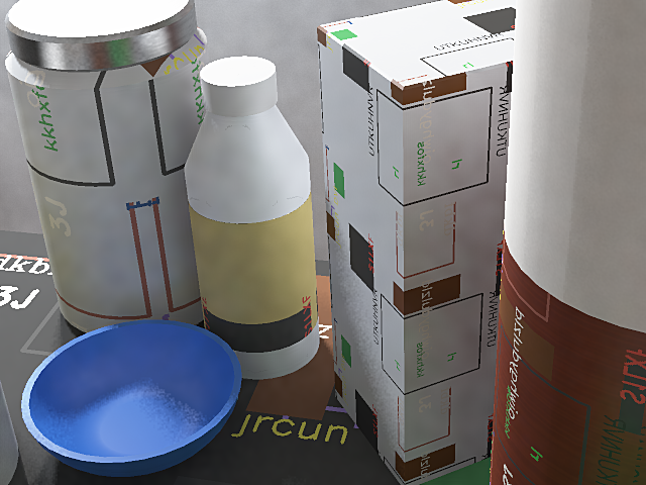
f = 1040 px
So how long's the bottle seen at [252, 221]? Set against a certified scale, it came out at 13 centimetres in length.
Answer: 13 centimetres.
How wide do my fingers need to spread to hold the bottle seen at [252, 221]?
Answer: 4.6 centimetres wide.
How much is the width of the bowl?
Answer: 7.9 centimetres
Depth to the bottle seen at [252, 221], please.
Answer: That's 38.6 centimetres.
